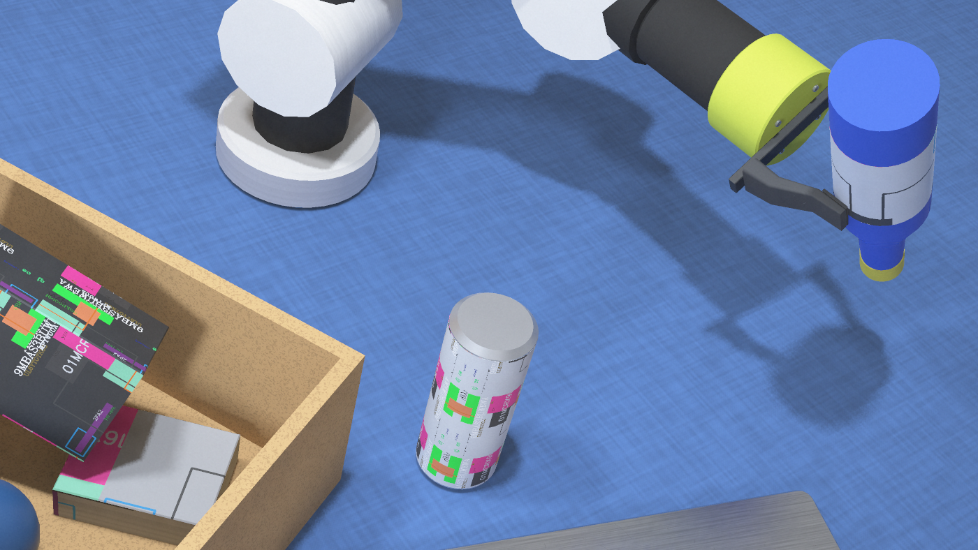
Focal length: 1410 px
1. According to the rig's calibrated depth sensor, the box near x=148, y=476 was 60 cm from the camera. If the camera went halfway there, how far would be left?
30 cm
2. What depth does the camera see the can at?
59.9 cm
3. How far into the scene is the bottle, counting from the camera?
57.2 cm
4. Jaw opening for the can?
3.8 cm
